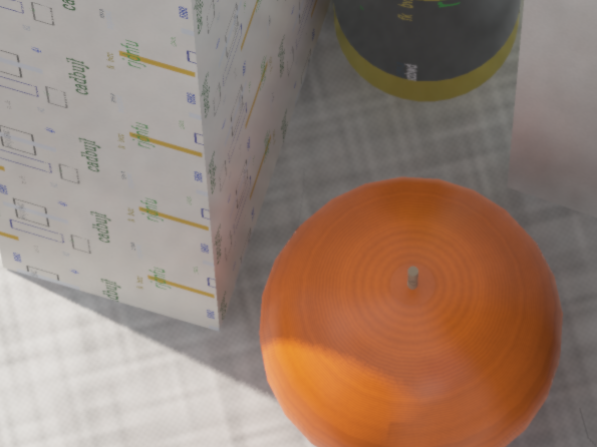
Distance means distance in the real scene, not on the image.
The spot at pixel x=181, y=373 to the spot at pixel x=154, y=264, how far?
Approx. 4.4 cm
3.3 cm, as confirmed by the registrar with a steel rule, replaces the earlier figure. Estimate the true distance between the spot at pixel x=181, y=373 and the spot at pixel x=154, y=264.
3.3 cm
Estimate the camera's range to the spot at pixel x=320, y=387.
Approx. 87.5 cm
